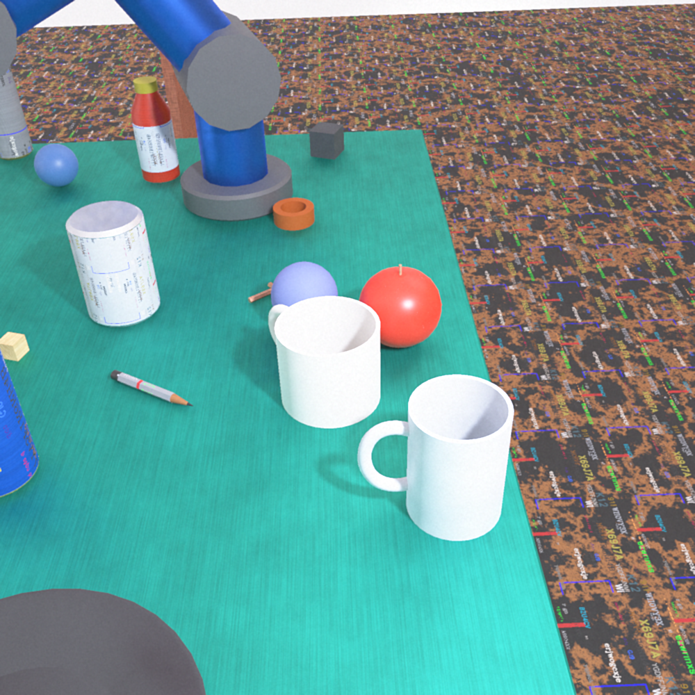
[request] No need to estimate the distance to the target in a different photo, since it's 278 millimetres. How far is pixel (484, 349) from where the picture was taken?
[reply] 2198 millimetres
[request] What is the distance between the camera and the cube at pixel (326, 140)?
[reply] 1136 millimetres
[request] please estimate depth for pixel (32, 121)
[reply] 3683 millimetres
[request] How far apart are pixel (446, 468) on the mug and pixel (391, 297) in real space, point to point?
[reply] 229 millimetres
